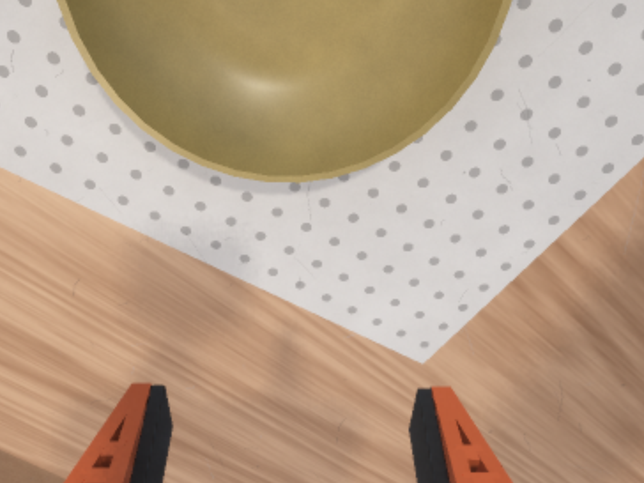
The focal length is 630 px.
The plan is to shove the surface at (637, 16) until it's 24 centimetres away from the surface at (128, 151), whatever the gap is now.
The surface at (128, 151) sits 28.4 centimetres from the camera.
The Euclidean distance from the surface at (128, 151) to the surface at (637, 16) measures 21.5 centimetres.
